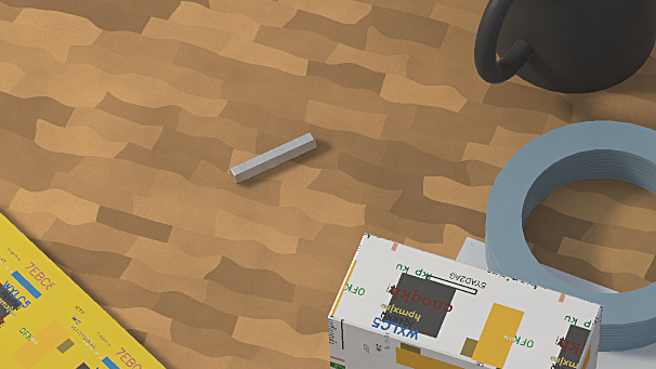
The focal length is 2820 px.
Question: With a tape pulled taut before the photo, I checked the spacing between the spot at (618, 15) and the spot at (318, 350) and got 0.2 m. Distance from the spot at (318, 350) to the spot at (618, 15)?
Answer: 0.2 m

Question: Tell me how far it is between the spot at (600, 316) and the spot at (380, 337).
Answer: 0.08 m

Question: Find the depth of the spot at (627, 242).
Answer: 1.25 m

